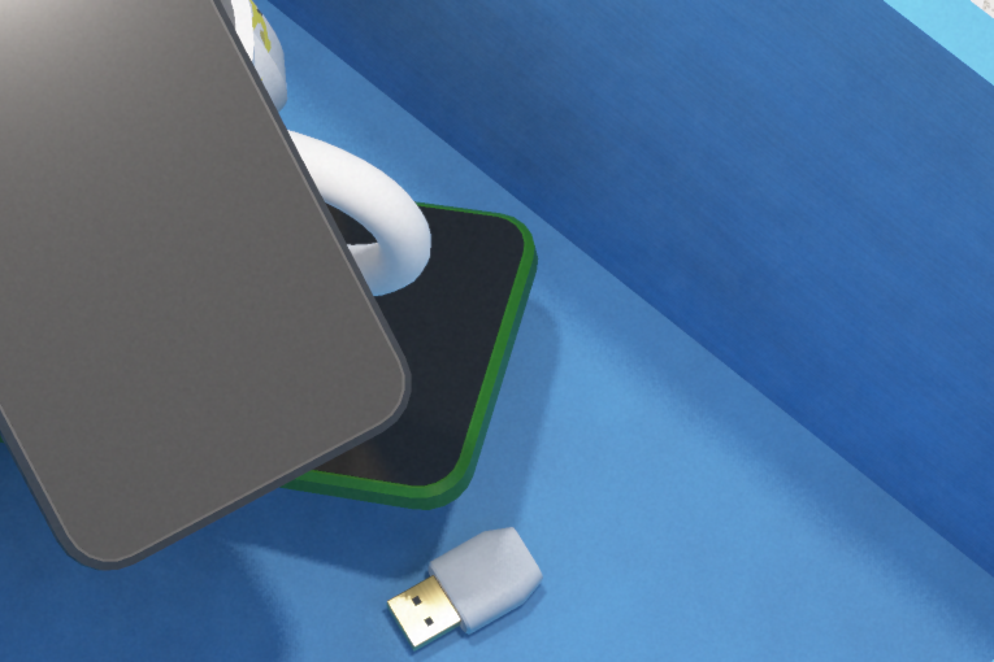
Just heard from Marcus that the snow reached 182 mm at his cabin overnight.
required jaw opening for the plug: 18 mm
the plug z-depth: 818 mm
